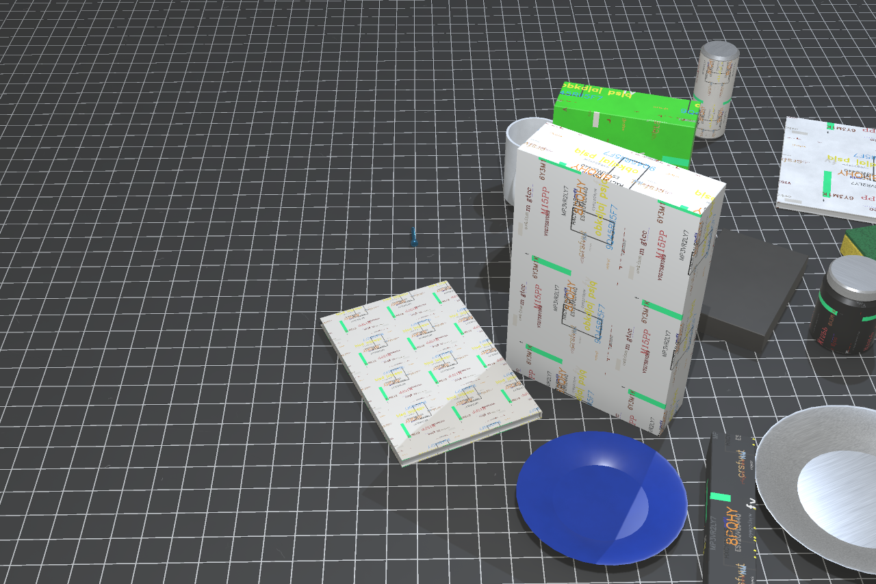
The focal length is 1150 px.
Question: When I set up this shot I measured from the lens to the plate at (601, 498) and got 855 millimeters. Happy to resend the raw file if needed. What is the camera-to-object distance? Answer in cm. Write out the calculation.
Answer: Depth = 85.5 cm (from the question)
Answer: 85.5 cm
